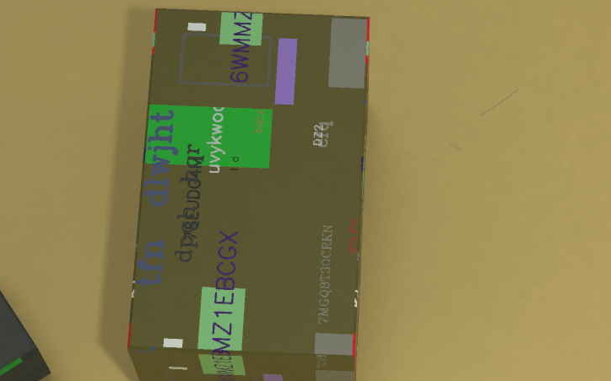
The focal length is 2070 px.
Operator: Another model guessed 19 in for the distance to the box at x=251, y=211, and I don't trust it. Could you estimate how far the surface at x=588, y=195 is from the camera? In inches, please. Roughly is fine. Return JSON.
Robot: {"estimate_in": 29}
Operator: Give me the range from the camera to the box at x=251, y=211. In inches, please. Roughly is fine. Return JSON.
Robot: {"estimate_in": 26}
